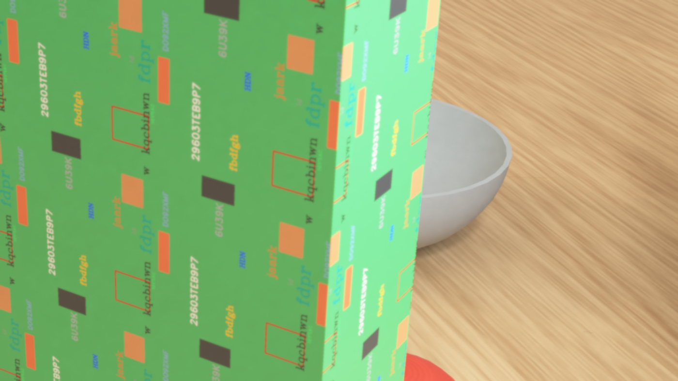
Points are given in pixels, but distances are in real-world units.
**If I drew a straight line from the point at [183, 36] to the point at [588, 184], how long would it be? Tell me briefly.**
Around 51.7 cm, point to point.

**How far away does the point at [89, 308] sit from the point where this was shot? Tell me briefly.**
Around 36.7 cm.

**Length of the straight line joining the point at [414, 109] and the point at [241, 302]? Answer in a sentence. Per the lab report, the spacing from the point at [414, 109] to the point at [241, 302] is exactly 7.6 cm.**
It's 7.6 cm, as stated.

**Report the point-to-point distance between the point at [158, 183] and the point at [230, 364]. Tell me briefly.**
Straight line: 5.9 cm.

